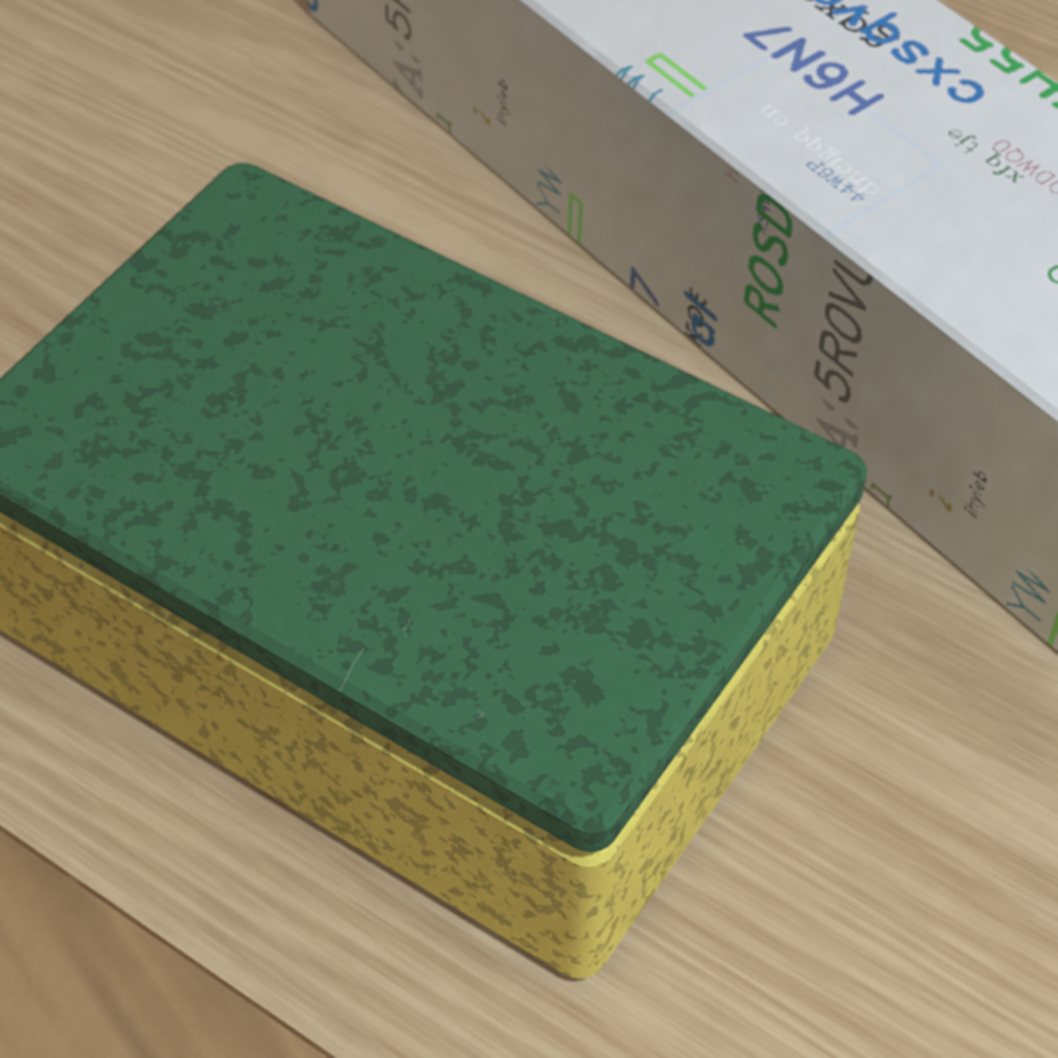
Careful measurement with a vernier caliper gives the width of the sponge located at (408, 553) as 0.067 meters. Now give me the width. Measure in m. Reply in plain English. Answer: Measured across, the sponge located at (408, 553) comes to 0.067 meters.
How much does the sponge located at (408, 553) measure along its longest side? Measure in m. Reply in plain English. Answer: The overall length of the sponge located at (408, 553) works out to 0.097 meters.
